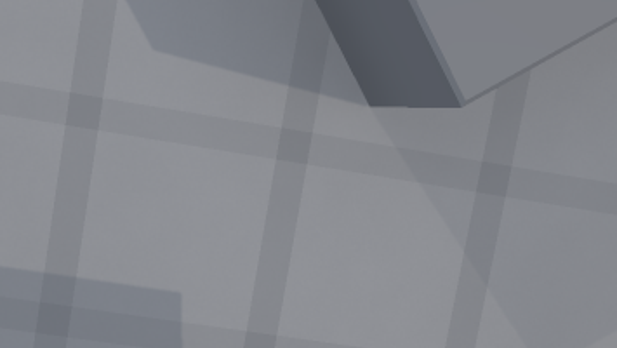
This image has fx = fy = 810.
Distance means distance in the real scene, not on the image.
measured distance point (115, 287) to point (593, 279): 0.11 meters
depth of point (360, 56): 0.17 meters
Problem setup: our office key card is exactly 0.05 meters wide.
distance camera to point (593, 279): 0.2 meters
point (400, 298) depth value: 0.19 meters
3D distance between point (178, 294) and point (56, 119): 0.05 meters
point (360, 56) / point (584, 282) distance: 0.08 meters
